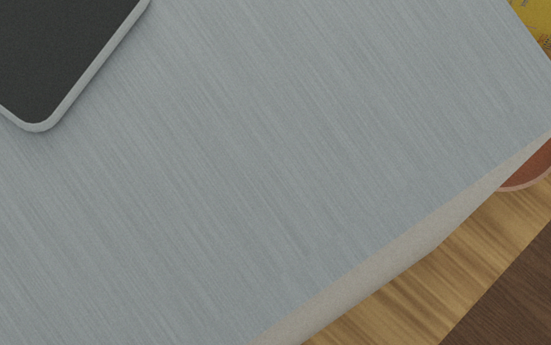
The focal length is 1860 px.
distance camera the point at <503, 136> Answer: 64.8 cm
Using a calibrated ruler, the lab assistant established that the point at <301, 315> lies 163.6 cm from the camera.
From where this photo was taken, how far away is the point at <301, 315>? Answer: 163.6 cm
